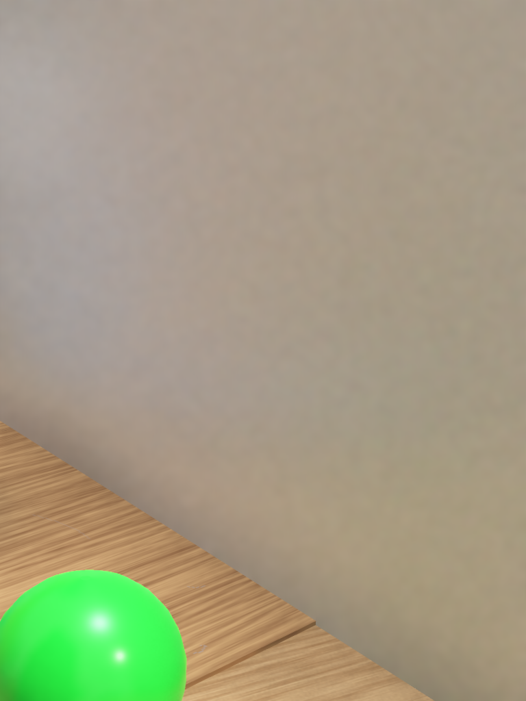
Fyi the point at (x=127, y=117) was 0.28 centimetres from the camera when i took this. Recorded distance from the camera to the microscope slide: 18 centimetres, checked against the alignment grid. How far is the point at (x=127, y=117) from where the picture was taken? It looks closer to 36.5 centimetres, so I'd double-check that 0.28 centimetres.
